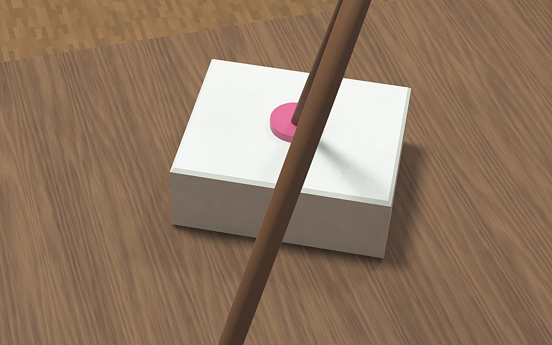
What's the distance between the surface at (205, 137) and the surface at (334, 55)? approximately 0.339 m
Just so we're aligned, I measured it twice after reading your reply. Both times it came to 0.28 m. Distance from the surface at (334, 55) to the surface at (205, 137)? 0.28 m
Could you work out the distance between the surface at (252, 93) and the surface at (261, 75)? approximately 0.015 m
